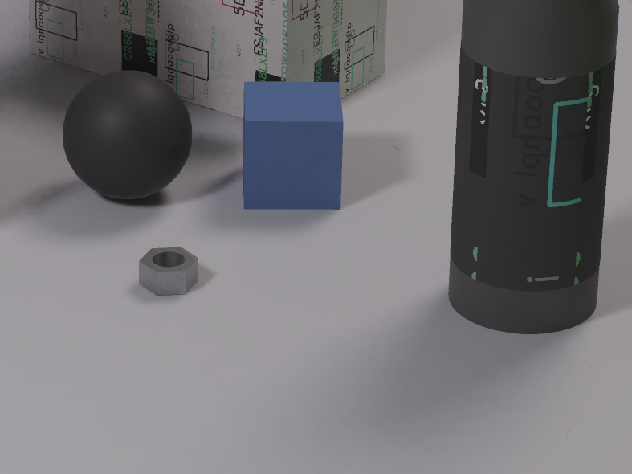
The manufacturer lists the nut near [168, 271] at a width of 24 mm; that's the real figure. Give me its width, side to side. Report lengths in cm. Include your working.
Actual size = 2.4 cm (your figure)
No estimate is needed, so the answer is 2.4 cm.
